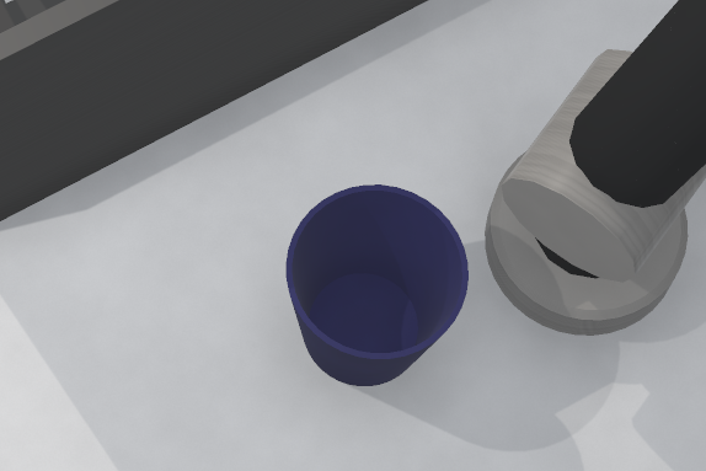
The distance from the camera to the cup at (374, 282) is 1.65 metres.
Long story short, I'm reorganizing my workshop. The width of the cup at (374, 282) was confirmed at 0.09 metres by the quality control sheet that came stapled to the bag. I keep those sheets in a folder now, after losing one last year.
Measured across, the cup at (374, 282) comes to 0.09 metres.
